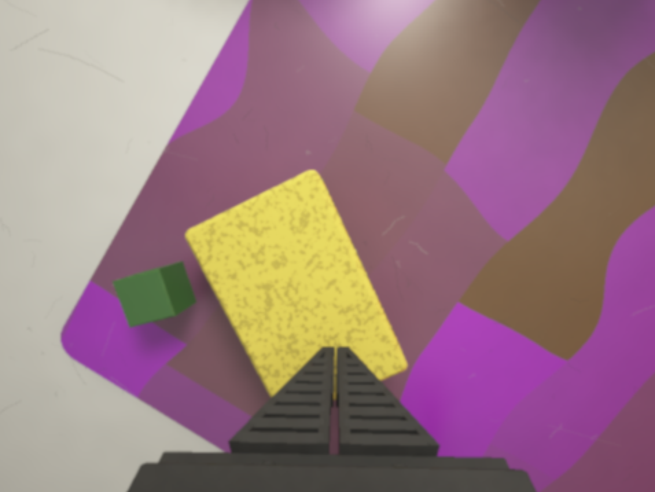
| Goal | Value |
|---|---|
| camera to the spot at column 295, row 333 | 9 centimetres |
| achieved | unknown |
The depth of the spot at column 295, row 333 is 14 centimetres.
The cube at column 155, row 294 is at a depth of 15 centimetres.
